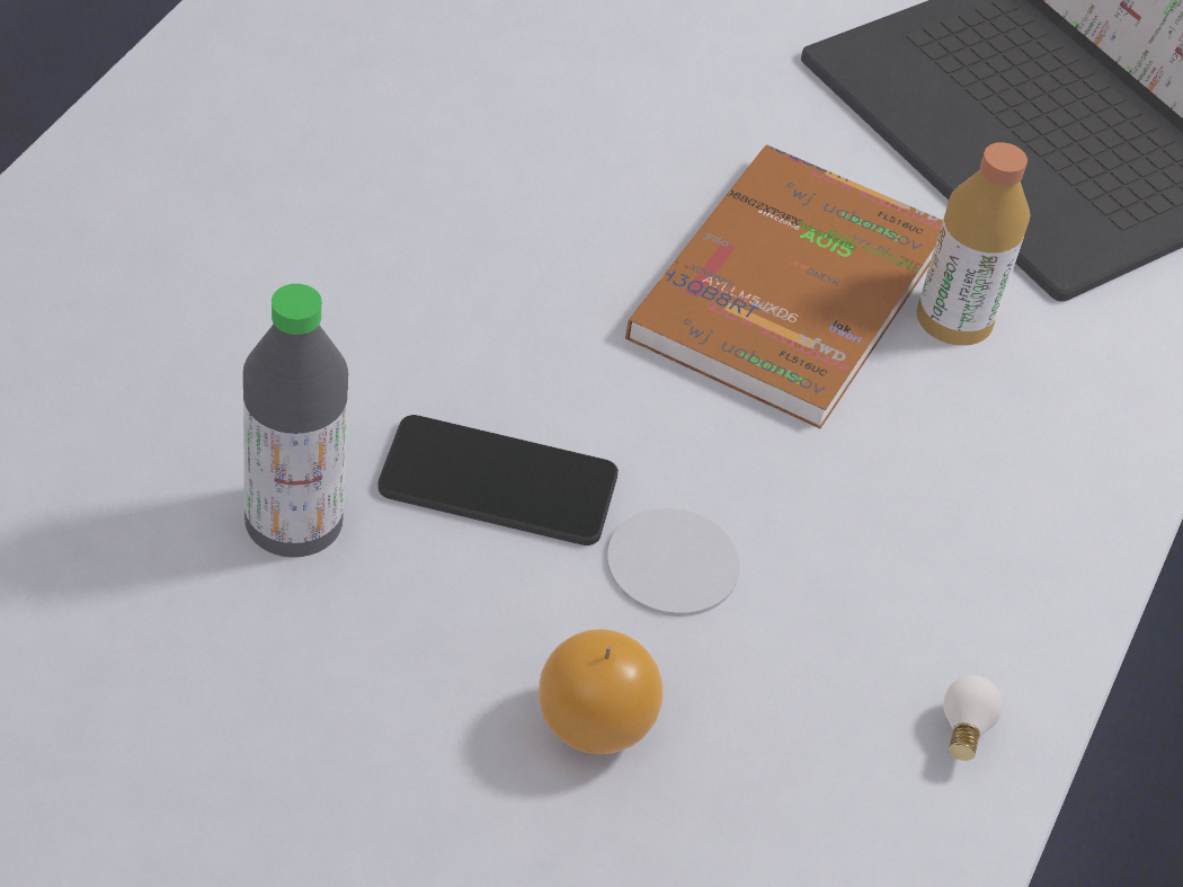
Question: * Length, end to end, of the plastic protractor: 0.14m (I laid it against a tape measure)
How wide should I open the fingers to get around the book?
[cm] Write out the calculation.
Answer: Depth ≈ 168.9 cm
Endpoints: (693, 237), (887, 327)
Span in pixels = √((887 − 693)² + (327 − 237)²) = 214 px
Focal length ≈ 2310 px
Actual span = depth × span in pixels / focal length = 168.9 × 214 / 2310 = 15.6 cm
